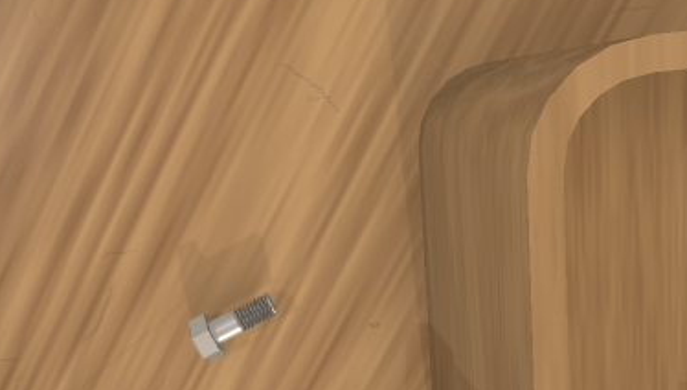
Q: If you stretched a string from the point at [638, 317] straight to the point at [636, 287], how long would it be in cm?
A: About 1 cm.
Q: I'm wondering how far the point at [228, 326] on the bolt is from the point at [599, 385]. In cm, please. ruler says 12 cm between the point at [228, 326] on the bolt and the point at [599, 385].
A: 12 cm.
